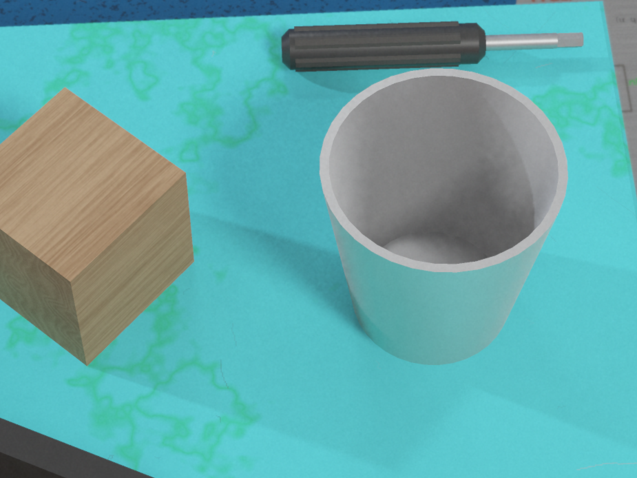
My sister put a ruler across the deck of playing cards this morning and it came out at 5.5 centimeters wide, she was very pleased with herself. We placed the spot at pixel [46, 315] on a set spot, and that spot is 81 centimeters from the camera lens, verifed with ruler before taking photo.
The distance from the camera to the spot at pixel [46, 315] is 81 centimeters.
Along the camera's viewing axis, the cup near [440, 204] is 83.7 centimeters out.
